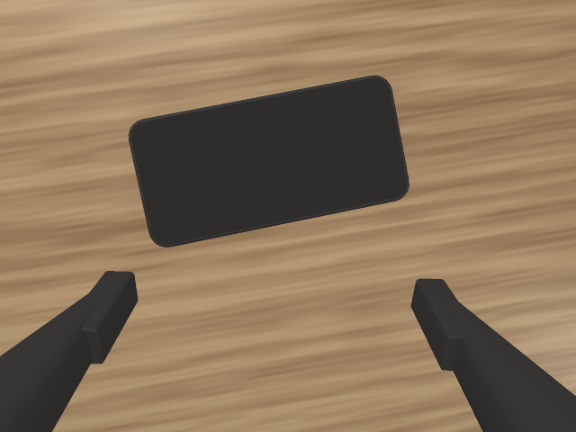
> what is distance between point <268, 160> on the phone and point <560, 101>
Looks like 18.9 cm.
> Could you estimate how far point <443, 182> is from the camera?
Its depth is about 24.5 cm.
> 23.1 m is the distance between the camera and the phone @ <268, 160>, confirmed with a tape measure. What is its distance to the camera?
I think there's been a mix-up: it looks like 23.1 cm, not 23.1 m.
